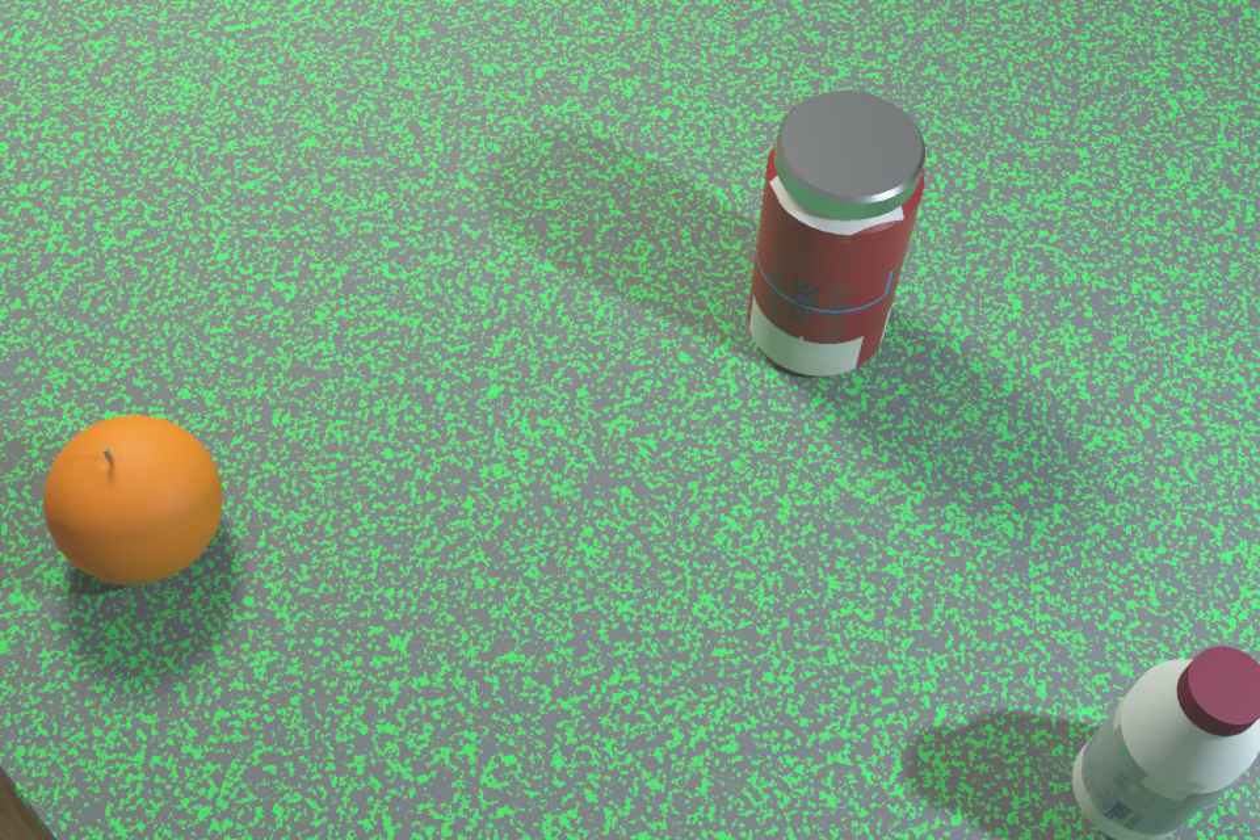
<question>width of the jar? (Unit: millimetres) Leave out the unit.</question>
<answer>68</answer>
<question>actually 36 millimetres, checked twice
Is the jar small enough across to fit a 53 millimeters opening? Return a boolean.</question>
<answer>true</answer>
